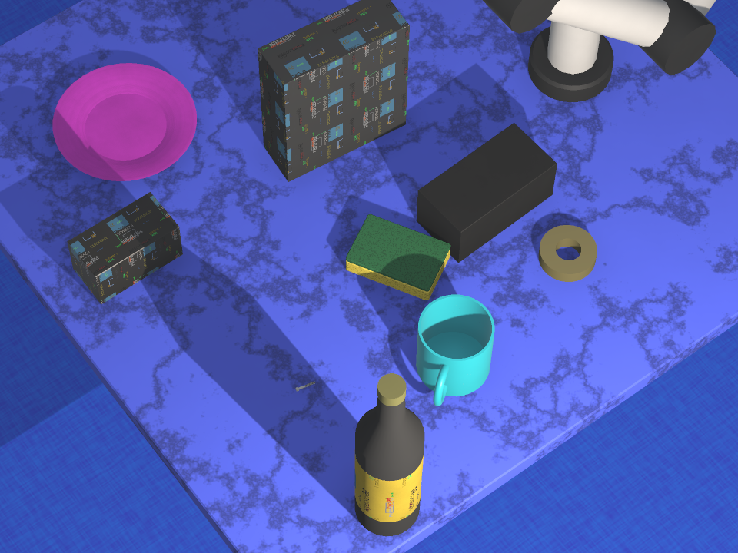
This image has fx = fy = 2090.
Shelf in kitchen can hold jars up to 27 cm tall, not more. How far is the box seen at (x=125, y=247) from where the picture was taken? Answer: Roughly 253 cm from the viewpoint.
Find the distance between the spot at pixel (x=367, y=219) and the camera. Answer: Depth: 260 cm.
